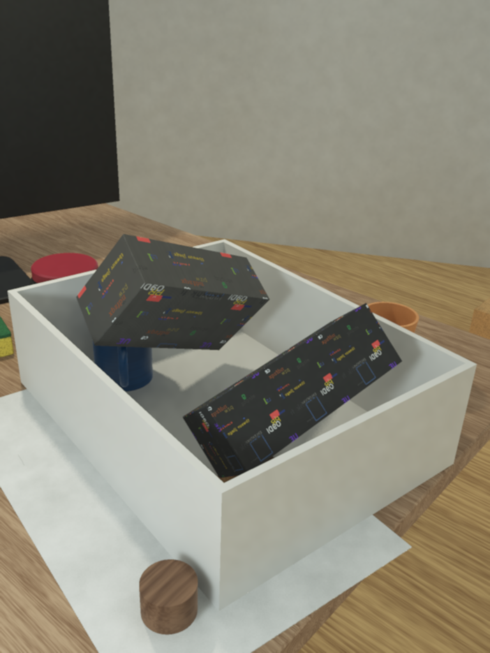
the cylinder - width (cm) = 4
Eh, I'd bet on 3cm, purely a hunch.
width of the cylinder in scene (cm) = 4
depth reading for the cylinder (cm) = 48
